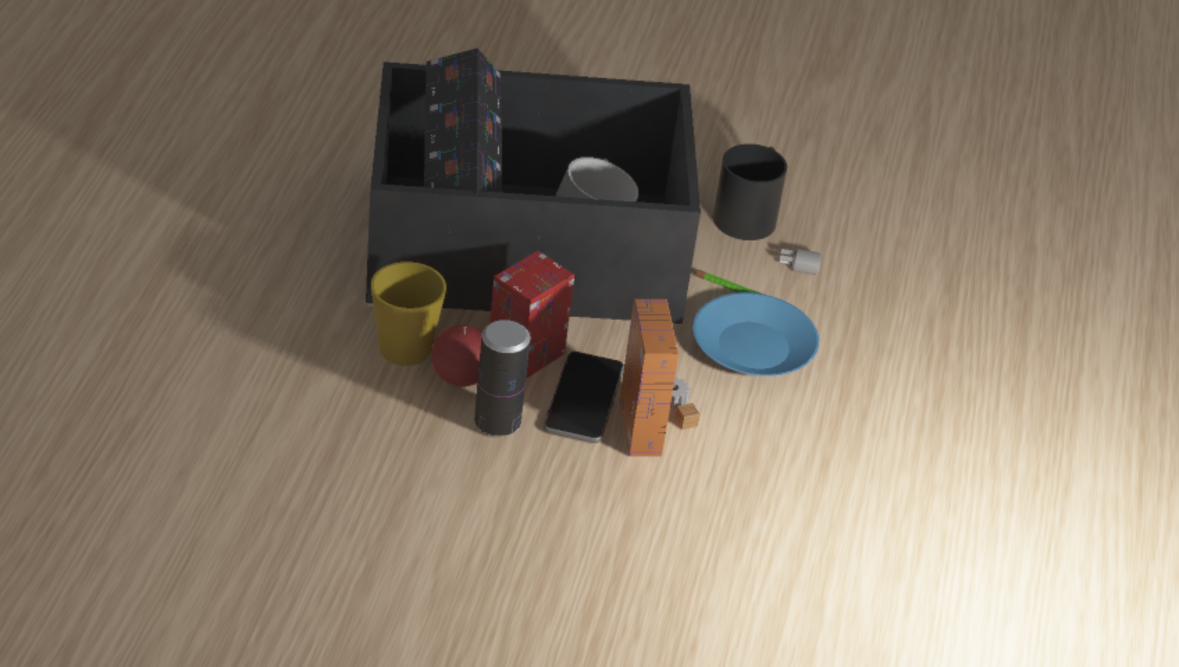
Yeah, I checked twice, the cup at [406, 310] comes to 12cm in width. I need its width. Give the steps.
Real size ≈ 12.0 cm (given)
Answer: 12.0 cm
